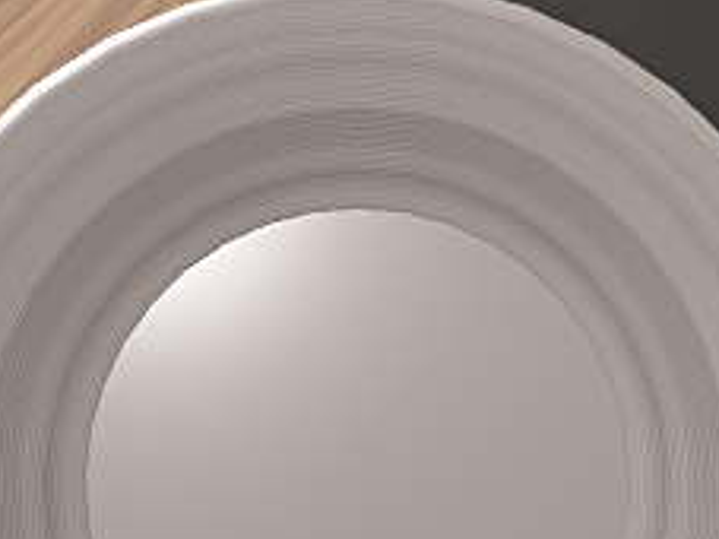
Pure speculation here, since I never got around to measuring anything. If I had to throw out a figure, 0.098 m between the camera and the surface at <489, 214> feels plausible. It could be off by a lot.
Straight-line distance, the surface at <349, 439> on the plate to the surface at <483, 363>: 0.026 m.
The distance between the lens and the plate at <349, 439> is 0.22 m.
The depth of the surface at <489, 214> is 0.223 m.
